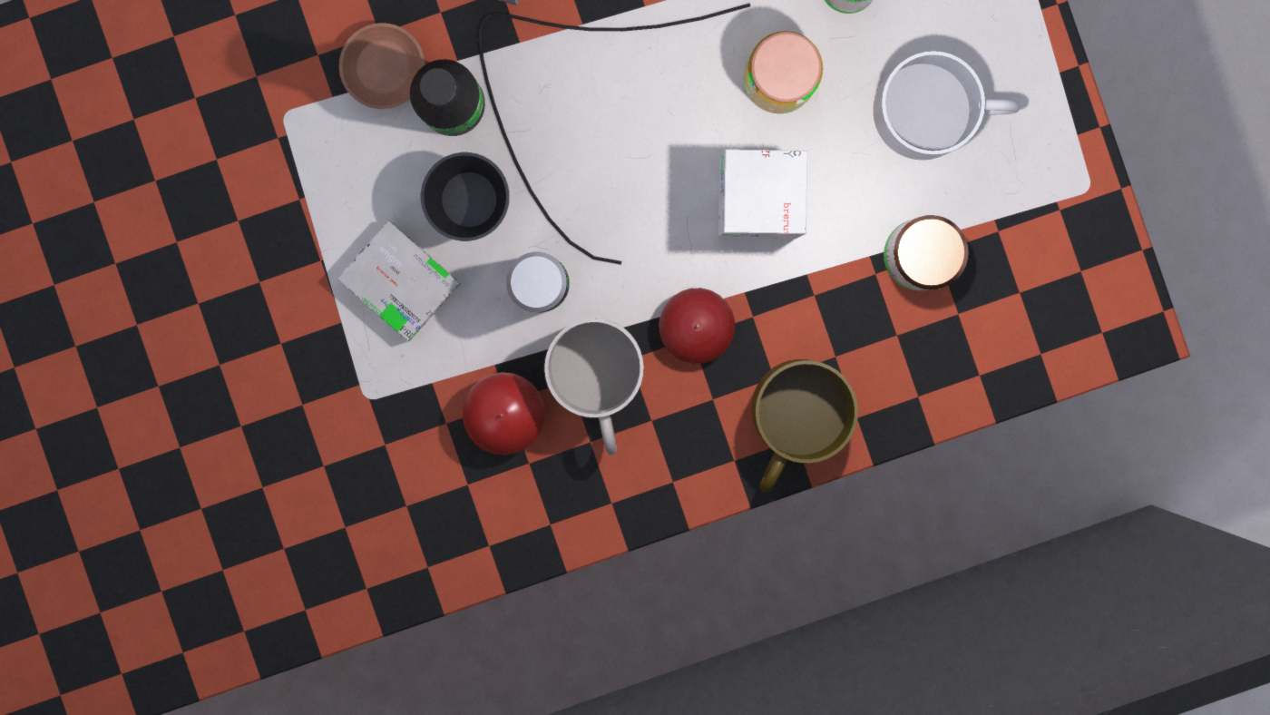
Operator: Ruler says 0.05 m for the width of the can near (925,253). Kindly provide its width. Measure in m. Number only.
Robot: 0.05
